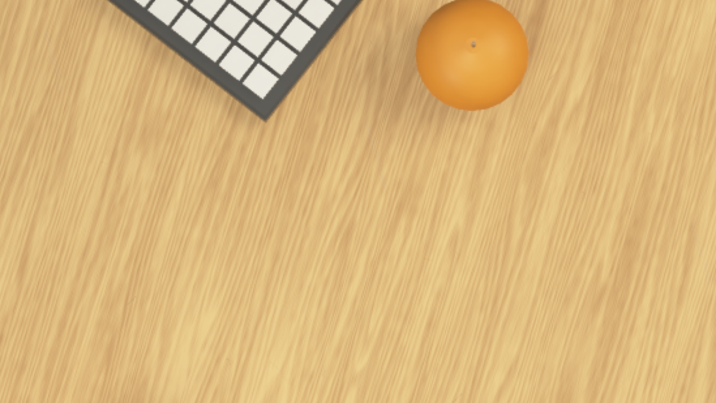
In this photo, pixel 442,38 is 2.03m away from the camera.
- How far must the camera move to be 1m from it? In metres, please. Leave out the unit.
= 1.03
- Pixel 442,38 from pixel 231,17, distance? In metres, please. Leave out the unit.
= 0.12
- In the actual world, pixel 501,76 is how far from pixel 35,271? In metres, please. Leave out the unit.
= 0.26
